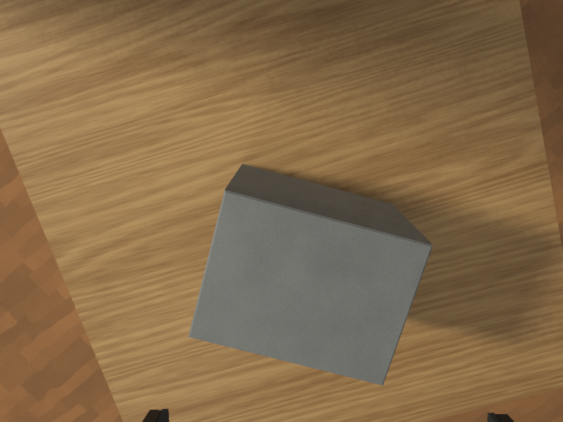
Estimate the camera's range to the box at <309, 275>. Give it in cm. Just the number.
21.2

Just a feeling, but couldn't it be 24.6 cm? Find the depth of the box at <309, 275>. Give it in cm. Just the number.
21.2

